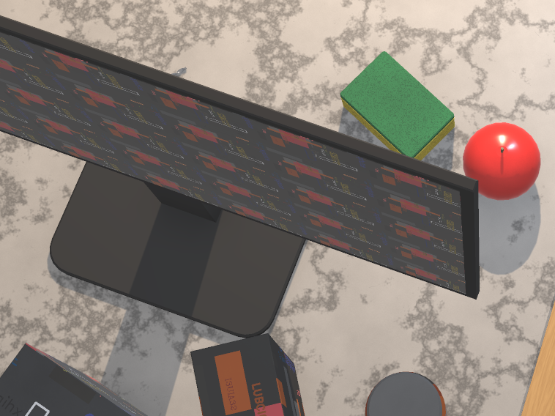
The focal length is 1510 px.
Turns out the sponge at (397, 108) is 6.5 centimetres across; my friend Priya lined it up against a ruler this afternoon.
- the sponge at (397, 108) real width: 6.5 centimetres
